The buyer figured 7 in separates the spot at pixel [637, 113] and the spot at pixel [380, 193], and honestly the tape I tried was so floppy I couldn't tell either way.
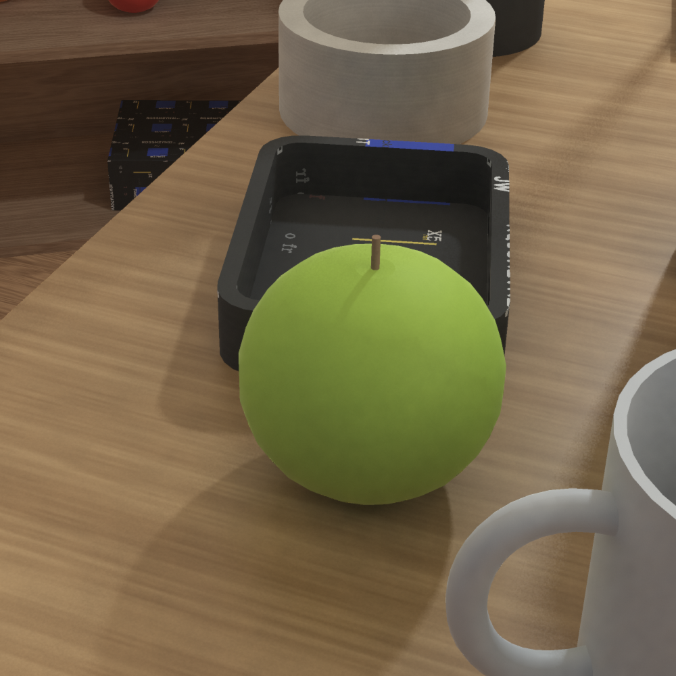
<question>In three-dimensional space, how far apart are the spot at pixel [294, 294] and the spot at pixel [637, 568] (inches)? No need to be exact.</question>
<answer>5</answer>
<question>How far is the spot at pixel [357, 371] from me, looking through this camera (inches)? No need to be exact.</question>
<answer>15</answer>
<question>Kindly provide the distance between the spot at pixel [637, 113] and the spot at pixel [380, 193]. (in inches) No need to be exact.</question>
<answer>6</answer>
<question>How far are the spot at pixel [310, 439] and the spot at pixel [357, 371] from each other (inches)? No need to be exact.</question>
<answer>1</answer>
